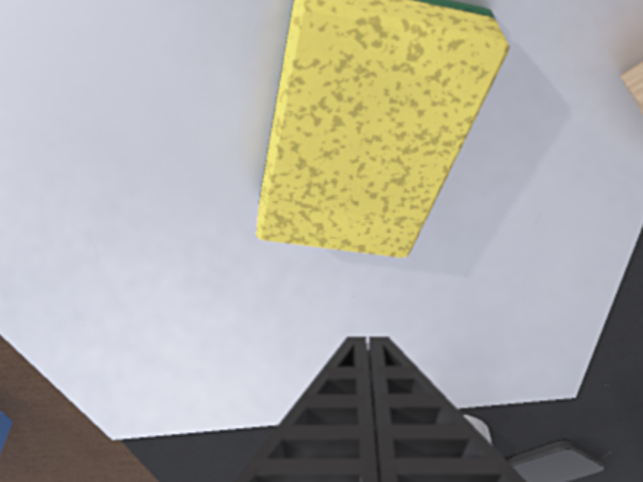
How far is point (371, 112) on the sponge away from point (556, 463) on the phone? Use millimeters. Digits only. 400
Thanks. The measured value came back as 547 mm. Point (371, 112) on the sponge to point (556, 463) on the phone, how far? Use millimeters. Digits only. 547
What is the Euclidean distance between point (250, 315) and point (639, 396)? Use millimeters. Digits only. 392
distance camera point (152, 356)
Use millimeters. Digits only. 456
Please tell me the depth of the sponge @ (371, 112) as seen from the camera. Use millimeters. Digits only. 244
